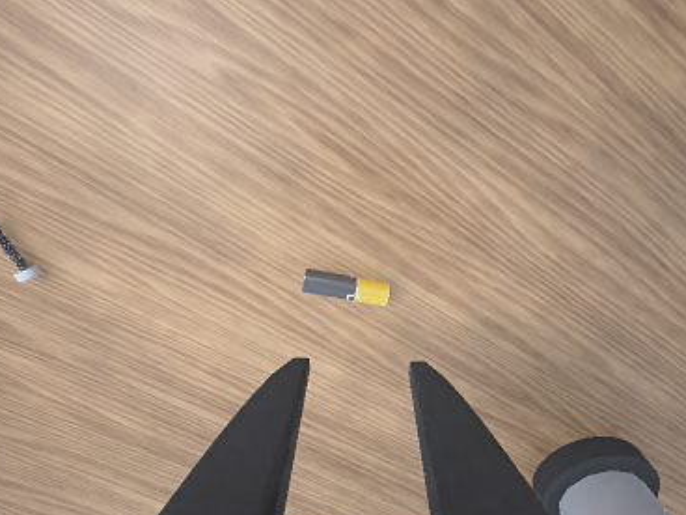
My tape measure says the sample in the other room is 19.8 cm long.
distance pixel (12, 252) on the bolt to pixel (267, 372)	15.9 cm
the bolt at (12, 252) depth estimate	21.5 cm
